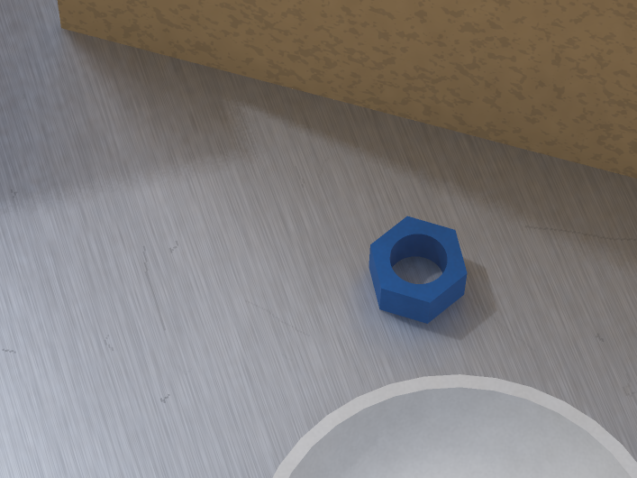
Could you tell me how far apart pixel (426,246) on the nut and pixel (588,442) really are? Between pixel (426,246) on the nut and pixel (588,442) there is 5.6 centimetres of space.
5.6 centimetres
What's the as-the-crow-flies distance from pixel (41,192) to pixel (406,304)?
Approx. 8 centimetres
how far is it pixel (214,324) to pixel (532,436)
Approx. 6.8 centimetres
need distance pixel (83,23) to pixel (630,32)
Approx. 12.2 centimetres
